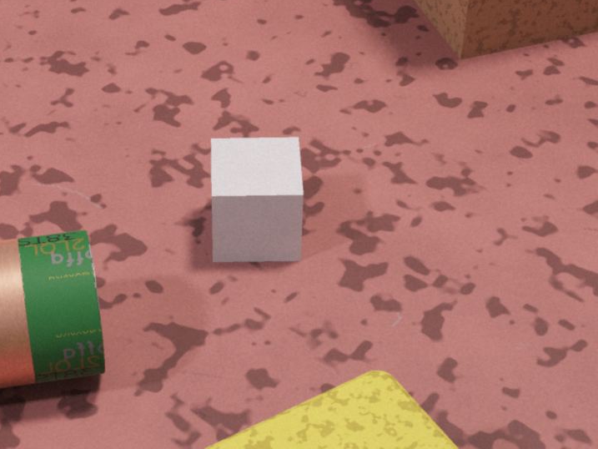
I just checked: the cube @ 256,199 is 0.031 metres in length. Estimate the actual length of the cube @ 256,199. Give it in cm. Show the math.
Actual span = 3.1 cm (from the question)
So the length is 3.1 cm.
